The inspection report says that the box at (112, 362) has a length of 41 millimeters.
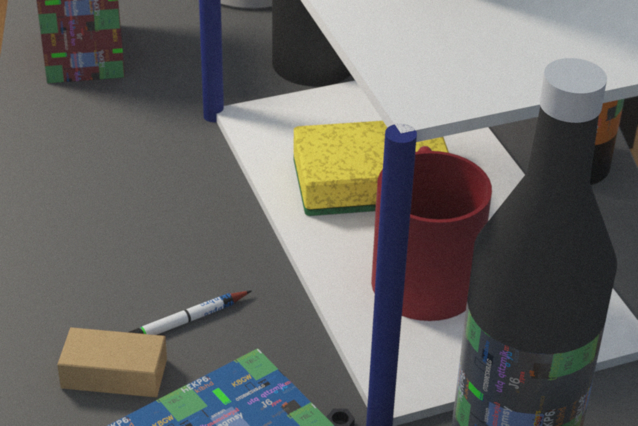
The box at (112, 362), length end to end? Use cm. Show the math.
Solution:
Physical span ≈ 4.1 cm (given)
No estimate is needed, so the answer is 4.1 cm.
